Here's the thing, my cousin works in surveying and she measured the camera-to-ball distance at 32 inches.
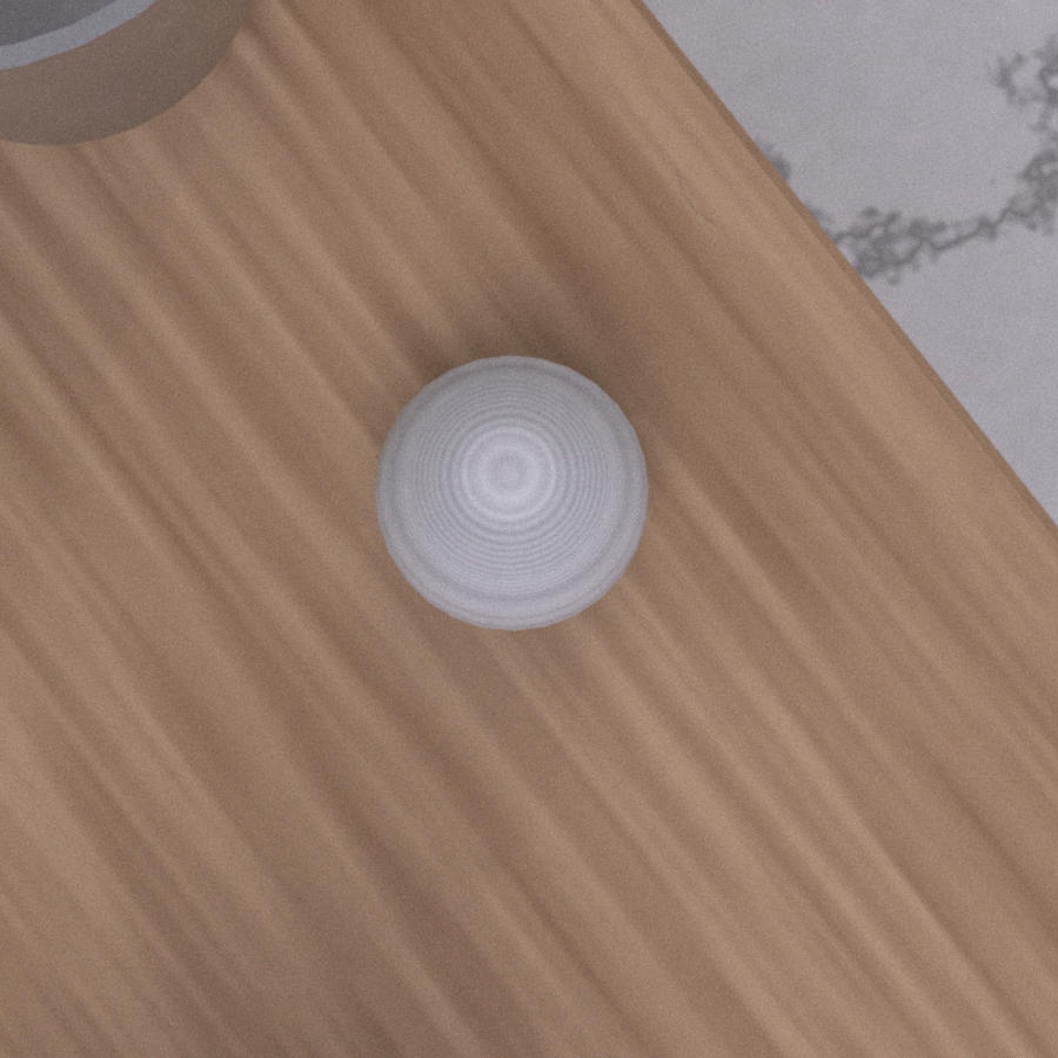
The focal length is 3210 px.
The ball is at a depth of 32 inches.
